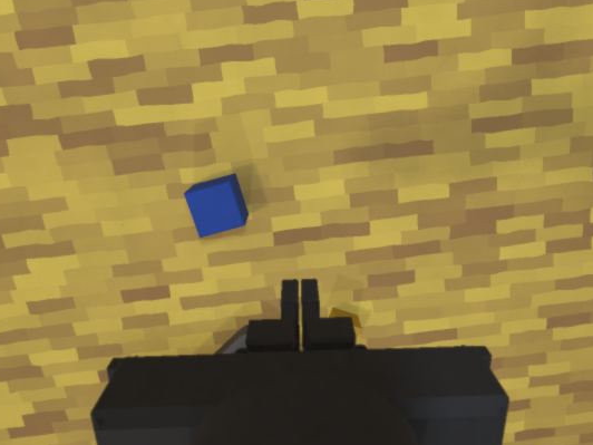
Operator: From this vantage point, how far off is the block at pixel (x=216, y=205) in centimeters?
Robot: 28.9
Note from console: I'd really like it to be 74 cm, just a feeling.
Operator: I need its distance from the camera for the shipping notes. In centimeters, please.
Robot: 28.9
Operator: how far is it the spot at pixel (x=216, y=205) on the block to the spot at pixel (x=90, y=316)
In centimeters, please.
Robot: 14.2
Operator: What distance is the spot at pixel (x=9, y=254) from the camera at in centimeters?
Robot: 32.9
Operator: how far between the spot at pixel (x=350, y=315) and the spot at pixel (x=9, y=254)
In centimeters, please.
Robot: 25.1
